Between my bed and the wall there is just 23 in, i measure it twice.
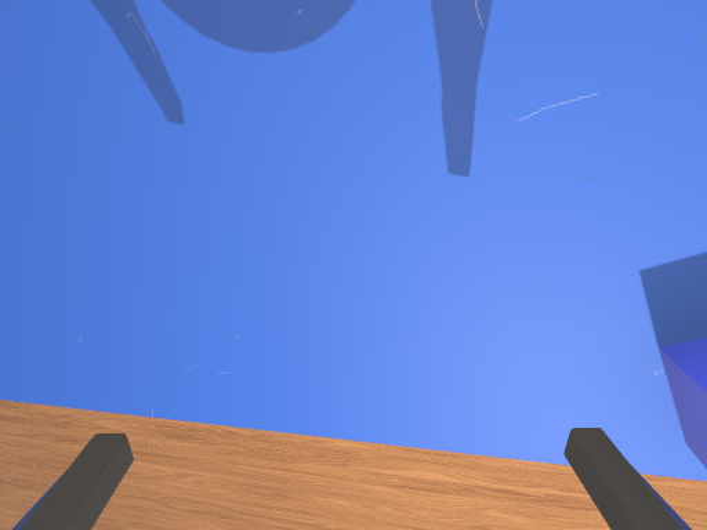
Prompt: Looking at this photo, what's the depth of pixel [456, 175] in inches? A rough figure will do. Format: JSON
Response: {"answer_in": 6}

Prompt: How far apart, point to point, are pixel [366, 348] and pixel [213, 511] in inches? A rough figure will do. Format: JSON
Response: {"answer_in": 66}

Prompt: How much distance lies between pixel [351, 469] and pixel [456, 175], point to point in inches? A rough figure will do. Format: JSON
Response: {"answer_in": 51}

